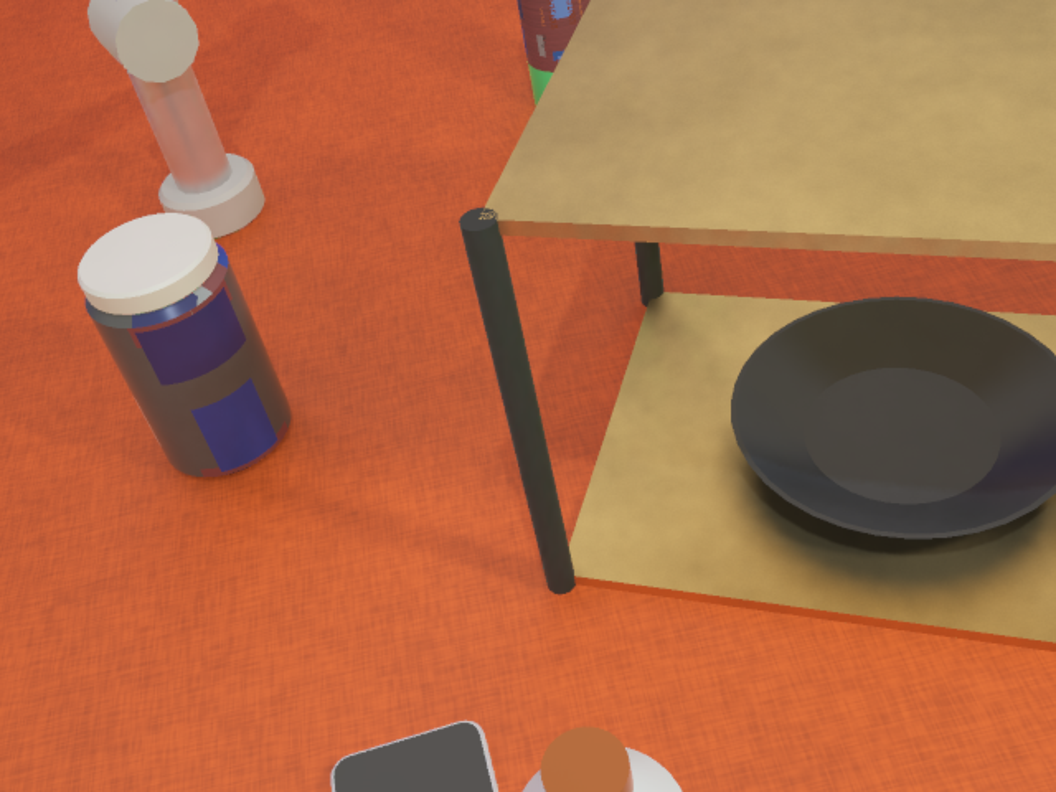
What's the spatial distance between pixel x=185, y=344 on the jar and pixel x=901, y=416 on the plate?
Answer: 397 mm
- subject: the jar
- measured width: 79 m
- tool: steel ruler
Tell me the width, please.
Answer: 79 m can't be right. It looks like about 79 mm.
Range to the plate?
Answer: 654 mm
